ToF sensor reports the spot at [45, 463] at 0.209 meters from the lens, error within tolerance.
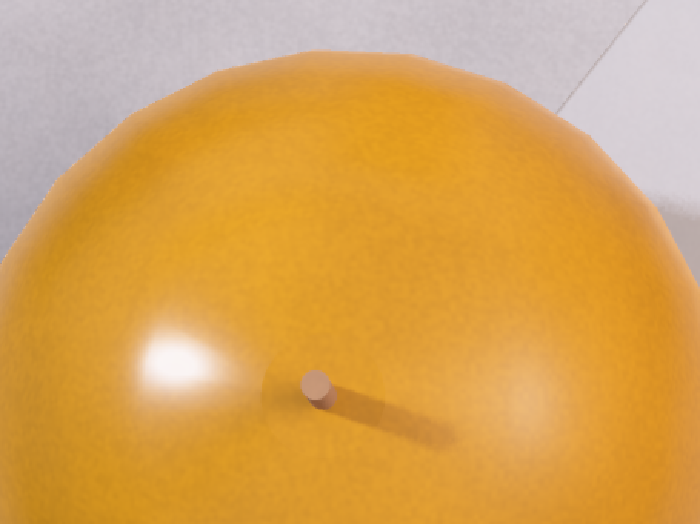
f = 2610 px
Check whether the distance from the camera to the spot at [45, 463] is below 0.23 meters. Yes.
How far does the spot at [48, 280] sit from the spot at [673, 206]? It comes to 0.077 meters.
